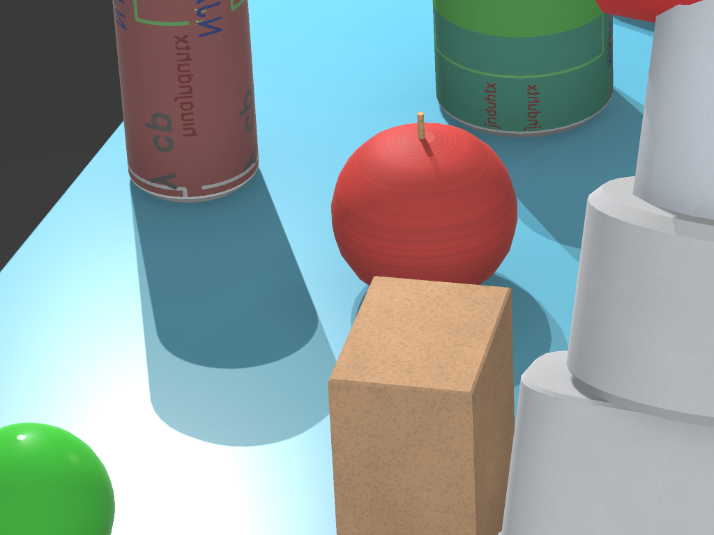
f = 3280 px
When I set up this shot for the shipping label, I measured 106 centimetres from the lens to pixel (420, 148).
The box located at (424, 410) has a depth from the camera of 90 centimetres.
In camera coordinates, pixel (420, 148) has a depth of 106 centimetres.
